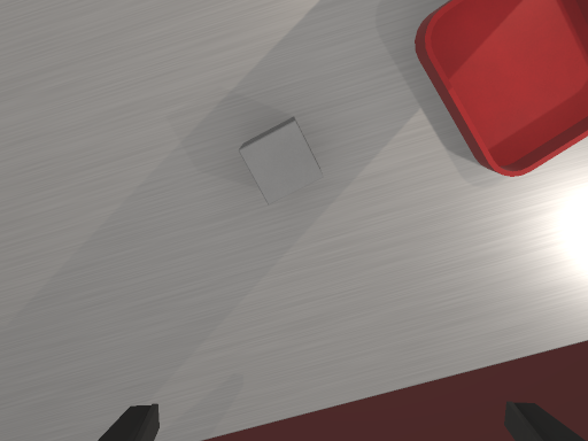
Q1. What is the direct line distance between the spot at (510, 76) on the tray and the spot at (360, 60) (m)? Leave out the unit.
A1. 0.078

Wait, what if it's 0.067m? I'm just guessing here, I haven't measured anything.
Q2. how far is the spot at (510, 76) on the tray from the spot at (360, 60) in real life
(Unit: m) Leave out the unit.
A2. 0.078

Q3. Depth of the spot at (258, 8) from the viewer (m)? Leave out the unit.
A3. 0.24

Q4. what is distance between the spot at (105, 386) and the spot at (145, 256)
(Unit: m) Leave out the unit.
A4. 0.092

